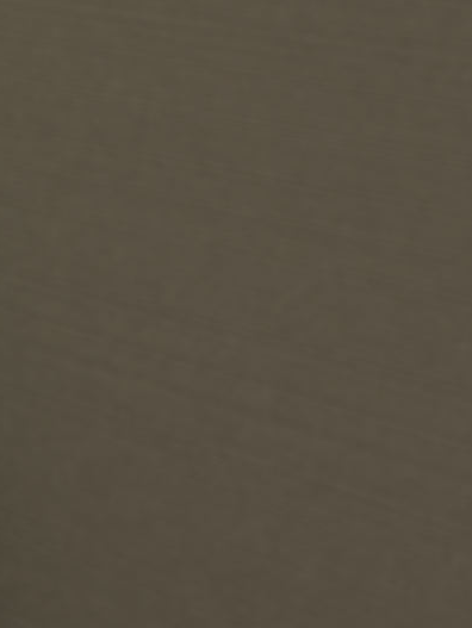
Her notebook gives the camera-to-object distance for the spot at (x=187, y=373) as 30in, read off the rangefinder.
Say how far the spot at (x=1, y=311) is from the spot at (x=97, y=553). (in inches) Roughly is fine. 3
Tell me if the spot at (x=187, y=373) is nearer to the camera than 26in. Nope.
